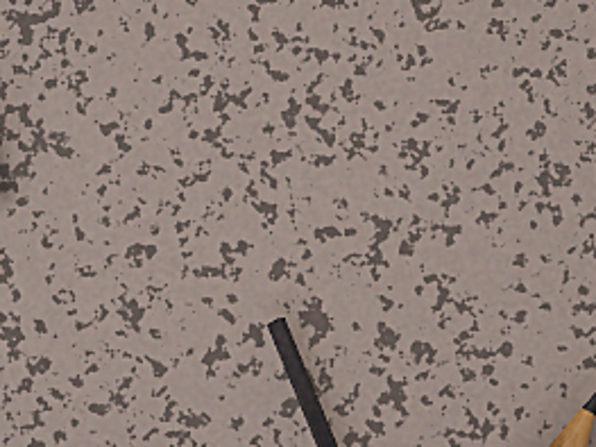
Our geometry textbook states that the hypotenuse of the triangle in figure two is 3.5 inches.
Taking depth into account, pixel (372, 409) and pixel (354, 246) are 1.3 inches apart.
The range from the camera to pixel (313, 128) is 9.1 inches.
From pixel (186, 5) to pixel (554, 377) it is 4.2 inches.
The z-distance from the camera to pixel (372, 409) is 8.9 inches.
